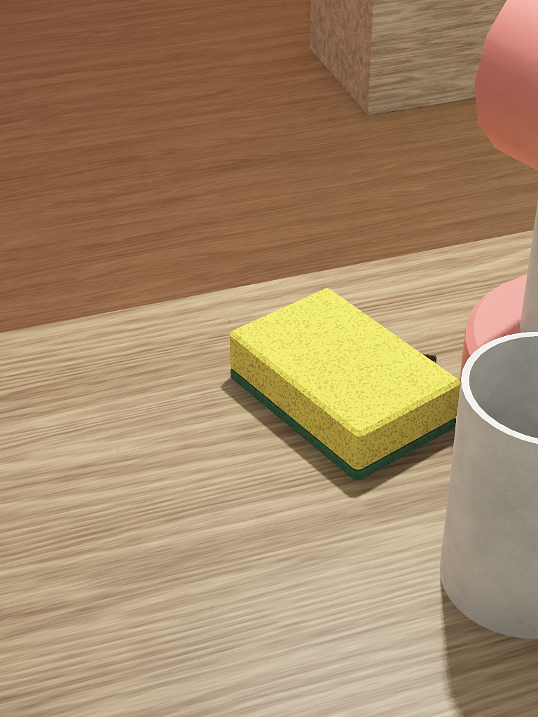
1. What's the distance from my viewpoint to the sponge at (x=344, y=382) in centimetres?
Roughly 63.8 centimeters
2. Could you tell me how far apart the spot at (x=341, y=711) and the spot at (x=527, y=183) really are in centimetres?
Roughly 200.7 centimeters
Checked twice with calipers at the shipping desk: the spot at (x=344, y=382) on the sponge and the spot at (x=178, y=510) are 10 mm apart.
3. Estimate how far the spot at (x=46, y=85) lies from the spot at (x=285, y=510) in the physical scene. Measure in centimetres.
Roughly 228.2 centimeters
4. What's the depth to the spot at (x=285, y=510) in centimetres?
Roughly 61.1 centimeters
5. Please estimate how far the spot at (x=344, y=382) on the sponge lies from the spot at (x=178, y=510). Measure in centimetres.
It looks closer to 10.2 centimeters, so I'd double-check that 10 mm.
